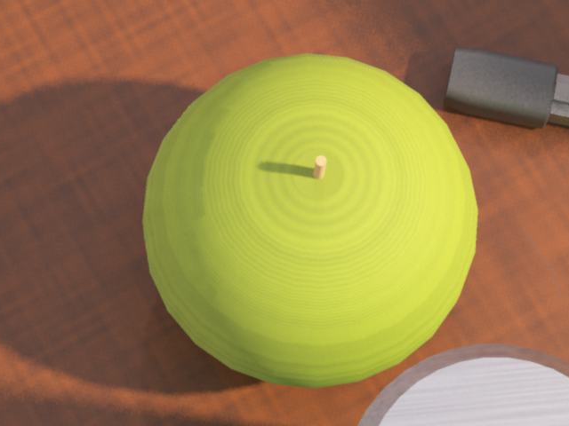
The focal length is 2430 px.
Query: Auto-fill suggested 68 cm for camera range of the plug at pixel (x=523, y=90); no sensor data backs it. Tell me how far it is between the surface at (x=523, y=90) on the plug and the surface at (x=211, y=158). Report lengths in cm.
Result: 10.9
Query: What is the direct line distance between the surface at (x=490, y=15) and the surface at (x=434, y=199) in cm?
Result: 10.3
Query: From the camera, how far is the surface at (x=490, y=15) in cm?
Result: 66.6
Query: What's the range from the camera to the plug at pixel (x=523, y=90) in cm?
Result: 64.7
